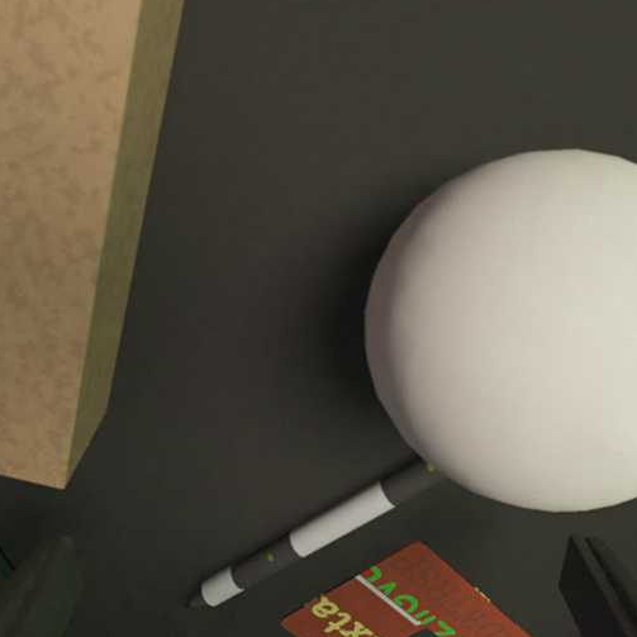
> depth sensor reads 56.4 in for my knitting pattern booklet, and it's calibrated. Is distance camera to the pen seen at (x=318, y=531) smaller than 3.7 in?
no
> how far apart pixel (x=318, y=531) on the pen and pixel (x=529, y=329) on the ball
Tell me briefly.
Approximately 3.8 in.
